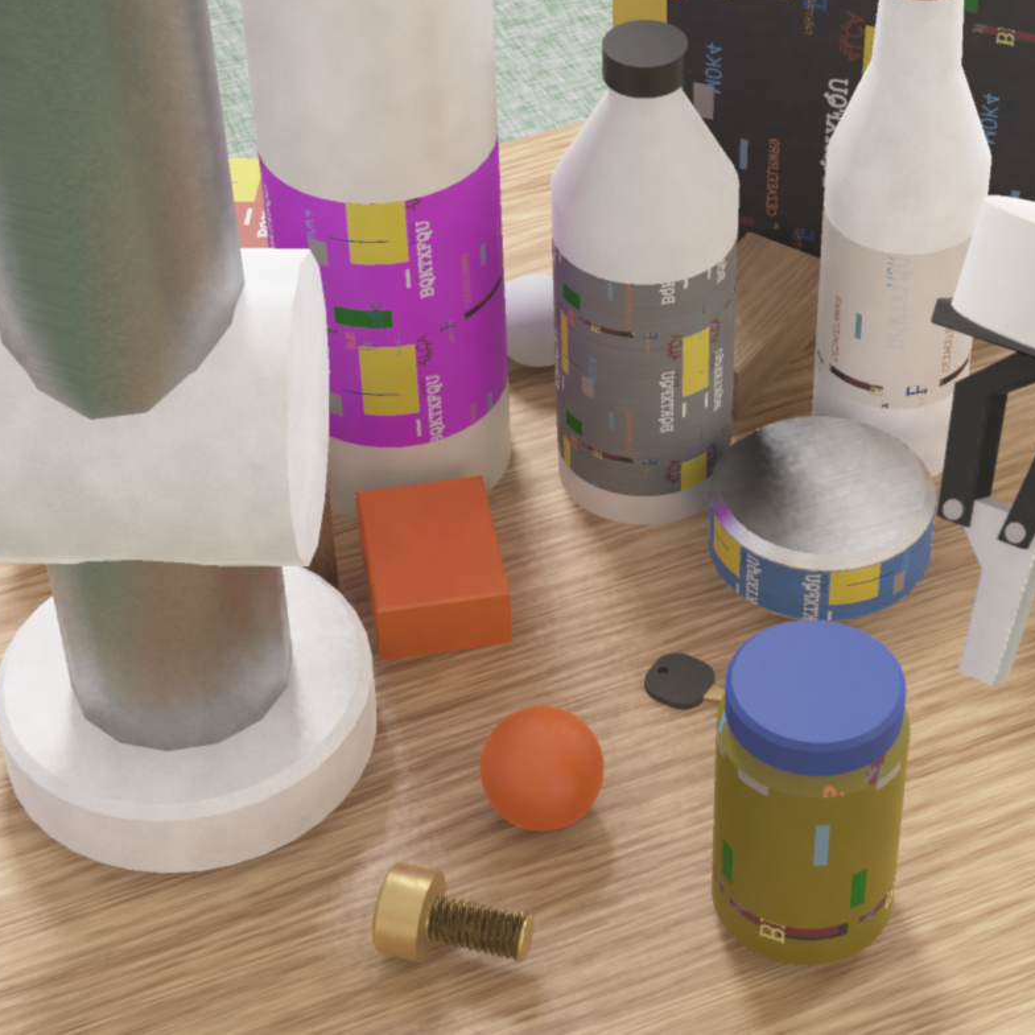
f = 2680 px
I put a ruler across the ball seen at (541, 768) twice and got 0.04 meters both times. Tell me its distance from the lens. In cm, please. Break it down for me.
Actual size ≈ 4.0 cm (your figure)
Endpoints: (481, 767), (603, 767)
Size in pixels = 603 − 481 = 122 px
Distance = focal length × actual size ÷ size in pixels = 2680 × 4.0 ÷ 122 = 87.9 cm
